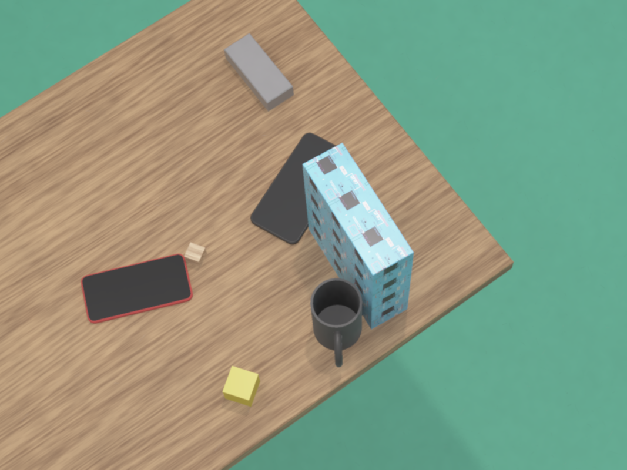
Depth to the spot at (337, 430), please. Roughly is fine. about 2.4 m
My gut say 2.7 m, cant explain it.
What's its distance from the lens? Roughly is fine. about 2.4 m
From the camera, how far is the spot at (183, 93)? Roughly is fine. about 1.9 m
